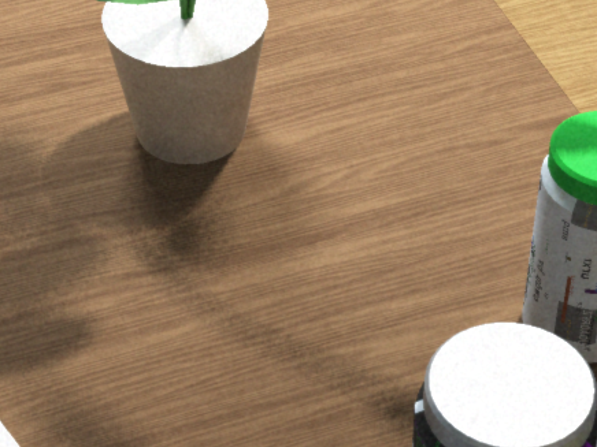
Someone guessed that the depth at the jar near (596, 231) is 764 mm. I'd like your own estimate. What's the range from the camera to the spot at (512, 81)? 1028 mm
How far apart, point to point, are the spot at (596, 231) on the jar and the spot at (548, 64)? 1310 mm
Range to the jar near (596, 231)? 796 mm
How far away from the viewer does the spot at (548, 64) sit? 2080 mm
